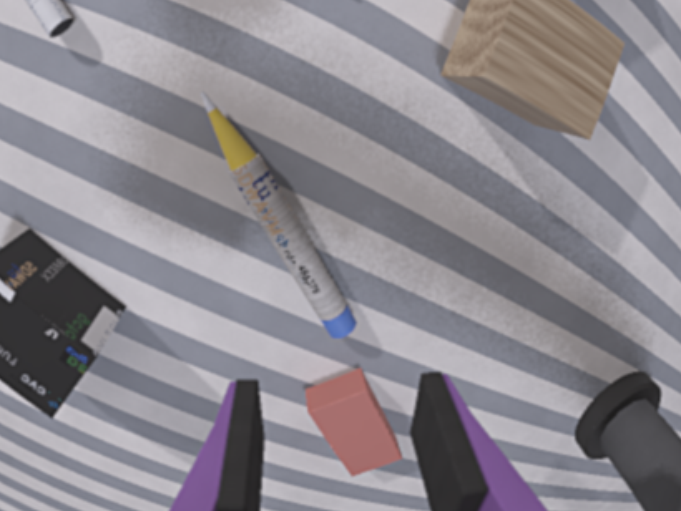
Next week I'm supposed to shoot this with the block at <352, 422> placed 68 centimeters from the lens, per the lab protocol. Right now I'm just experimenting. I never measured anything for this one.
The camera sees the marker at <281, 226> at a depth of 20 centimeters.
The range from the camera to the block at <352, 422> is 24 centimeters.
